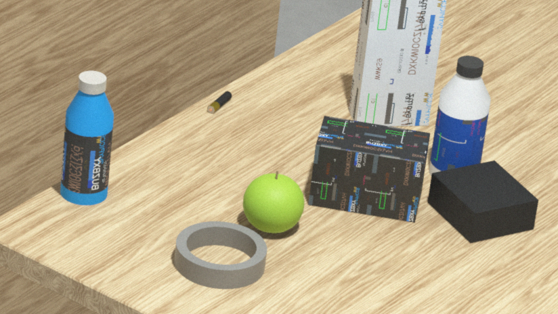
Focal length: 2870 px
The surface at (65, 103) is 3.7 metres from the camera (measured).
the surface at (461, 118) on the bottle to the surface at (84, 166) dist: 0.43 metres
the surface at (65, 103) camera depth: 3.7 metres
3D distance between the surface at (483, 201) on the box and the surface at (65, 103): 0.74 metres
